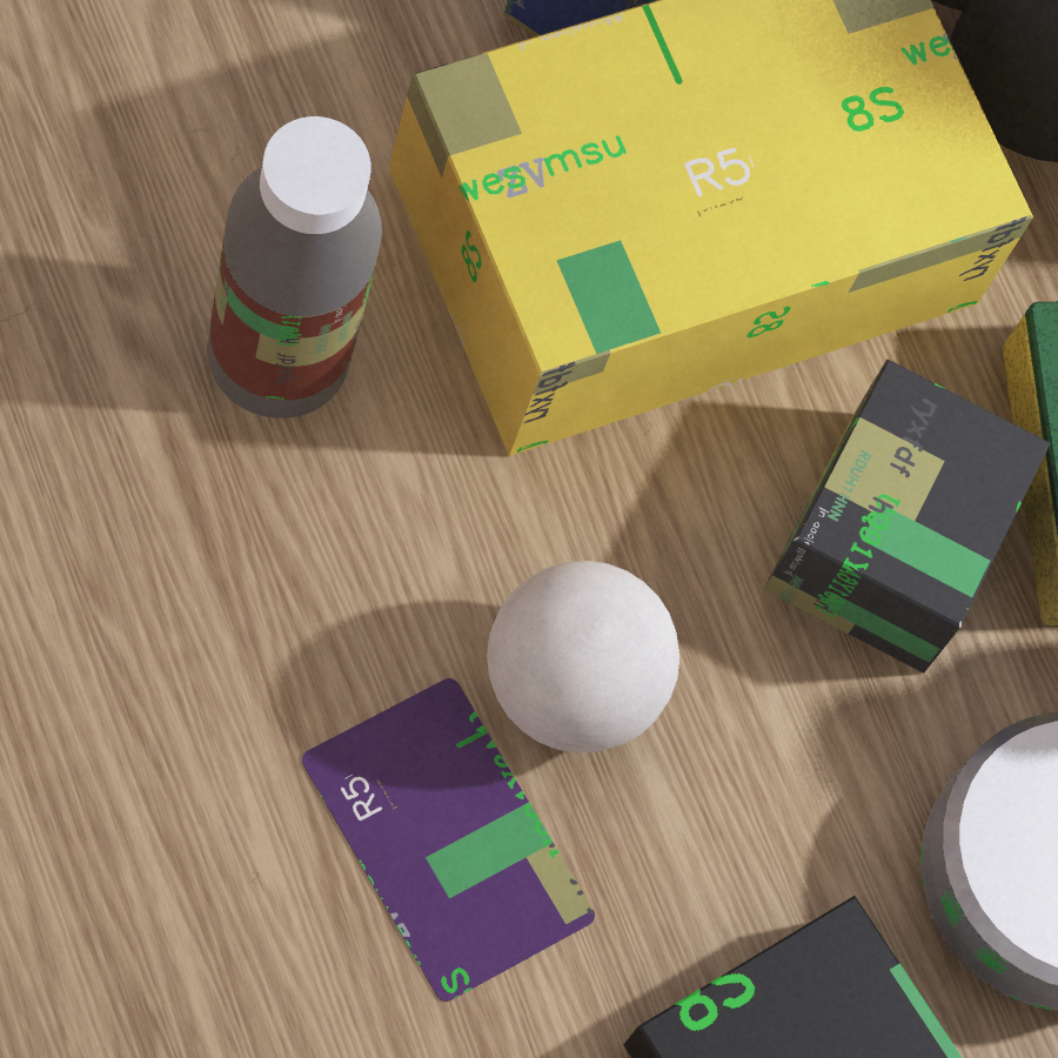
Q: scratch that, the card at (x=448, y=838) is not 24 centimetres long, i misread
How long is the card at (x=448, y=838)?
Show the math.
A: Distance from the camera ≈ 108.6 cm
Edge pixels: (377, 715), (520, 961)
Size in the image = √((520 - 377)² + (961 - 715)²) = 285 px
Focal length ≈ 3660 px
True size = distance from the camera · size in the image / focal length = 108.6 · 285 / 3660 = 8.5 cm
